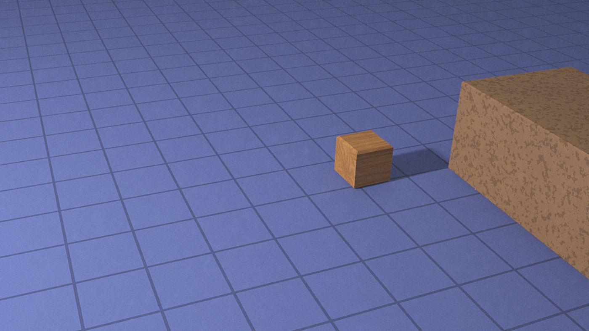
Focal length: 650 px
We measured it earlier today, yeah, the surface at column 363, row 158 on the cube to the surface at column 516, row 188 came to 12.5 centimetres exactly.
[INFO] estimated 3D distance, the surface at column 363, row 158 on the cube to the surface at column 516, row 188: 12.5 centimetres.
